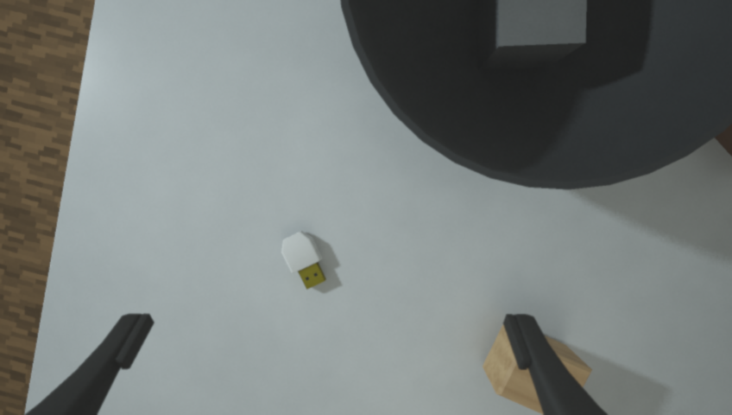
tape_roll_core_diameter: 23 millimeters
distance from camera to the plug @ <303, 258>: 208 millimeters
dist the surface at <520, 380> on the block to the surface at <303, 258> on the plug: 128 millimeters
